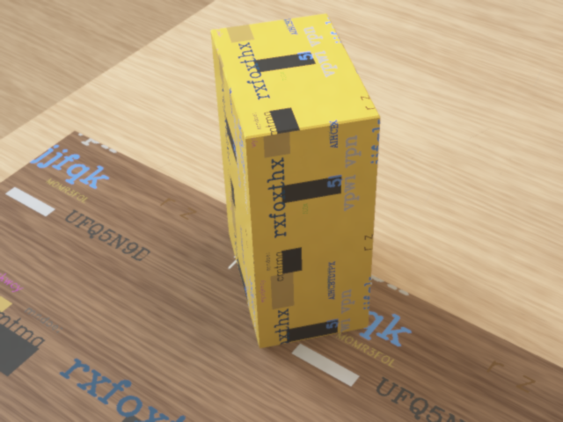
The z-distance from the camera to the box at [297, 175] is 17 in.
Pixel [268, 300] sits 19 in from the camera.
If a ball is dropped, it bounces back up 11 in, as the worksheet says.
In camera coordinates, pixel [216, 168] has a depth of 24 in.
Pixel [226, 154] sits 19 in from the camera.
